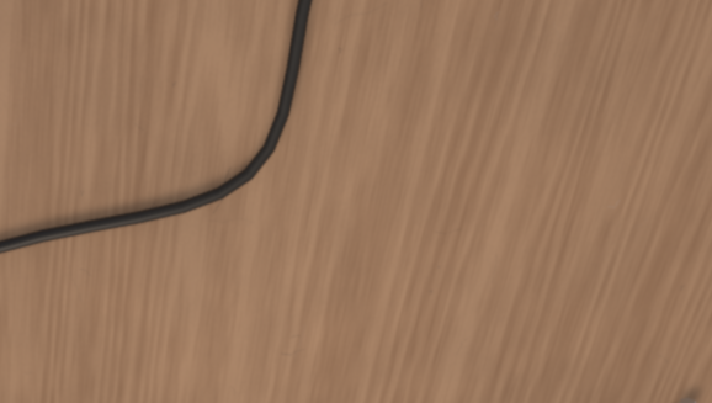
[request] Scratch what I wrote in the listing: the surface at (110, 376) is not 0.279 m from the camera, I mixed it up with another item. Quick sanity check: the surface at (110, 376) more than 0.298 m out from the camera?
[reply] no
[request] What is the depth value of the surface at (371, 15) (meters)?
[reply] 0.212 m
